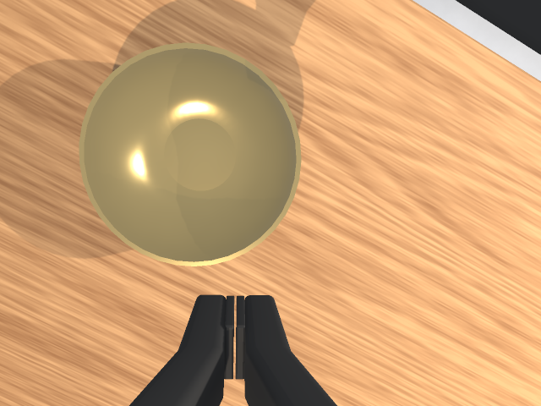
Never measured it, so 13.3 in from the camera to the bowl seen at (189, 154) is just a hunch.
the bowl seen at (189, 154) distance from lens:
10.3 in
